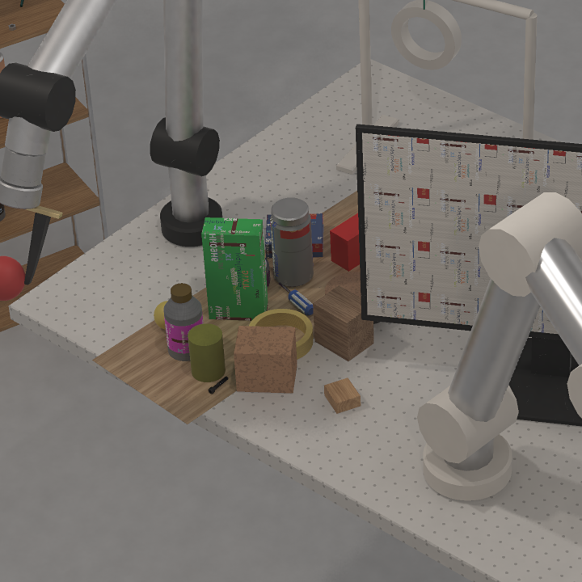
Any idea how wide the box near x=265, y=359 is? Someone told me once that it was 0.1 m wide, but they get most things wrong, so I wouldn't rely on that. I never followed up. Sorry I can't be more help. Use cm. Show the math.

Depth: about 312.0 cm
Opposite edges: (234, 358), (296, 360)
Size in pixels = sqrt((296 - 234)^2 + (360 - 358)^2) = 62 px
Focal length: about 2220 px
True size = depth * size in pixels / focal length = 312.0 * 62 / 2220 = 8.7 cm
